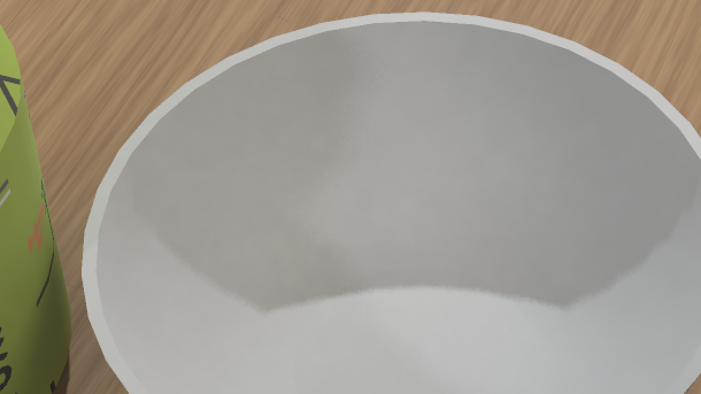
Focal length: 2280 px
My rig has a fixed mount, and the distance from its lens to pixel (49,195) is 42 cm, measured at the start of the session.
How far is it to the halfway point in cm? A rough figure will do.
21 cm
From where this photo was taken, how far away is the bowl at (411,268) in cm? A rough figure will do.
40 cm
